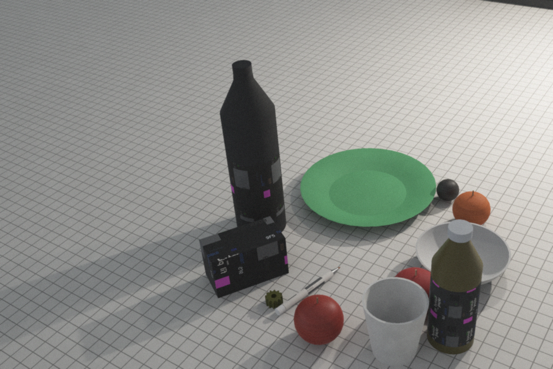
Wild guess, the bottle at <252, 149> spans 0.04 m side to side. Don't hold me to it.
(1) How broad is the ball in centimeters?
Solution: 3.8
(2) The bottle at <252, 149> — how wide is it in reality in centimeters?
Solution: 8.6
